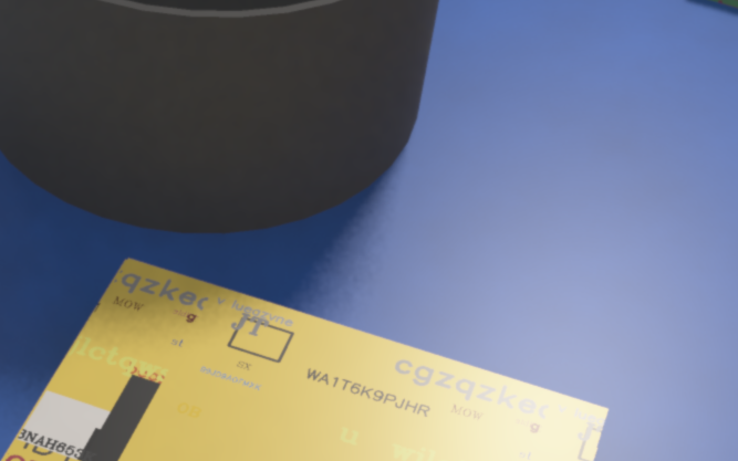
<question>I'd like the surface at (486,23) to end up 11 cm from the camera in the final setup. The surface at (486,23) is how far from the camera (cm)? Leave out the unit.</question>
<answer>72.1</answer>
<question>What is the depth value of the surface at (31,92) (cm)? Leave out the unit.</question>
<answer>60.1</answer>
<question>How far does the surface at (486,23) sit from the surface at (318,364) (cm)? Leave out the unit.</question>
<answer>21</answer>
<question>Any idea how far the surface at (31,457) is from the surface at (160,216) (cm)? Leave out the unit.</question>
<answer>11.9</answer>
